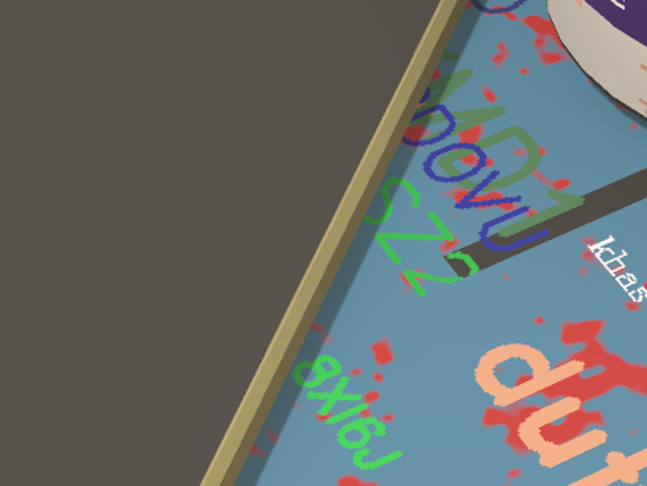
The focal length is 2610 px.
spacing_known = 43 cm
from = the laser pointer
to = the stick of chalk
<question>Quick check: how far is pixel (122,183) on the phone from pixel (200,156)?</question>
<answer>The distance is about 1.3 cm.</answer>
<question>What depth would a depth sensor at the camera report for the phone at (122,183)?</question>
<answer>Roughly 39.1 cm.</answer>
